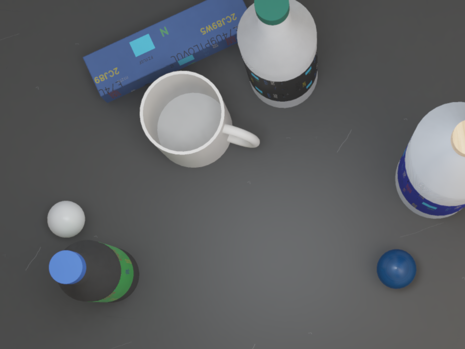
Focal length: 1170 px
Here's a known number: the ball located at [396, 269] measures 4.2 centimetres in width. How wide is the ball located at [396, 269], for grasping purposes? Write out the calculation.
Actual span = 4.2 cm, as given
So the width is 4.2 cm.
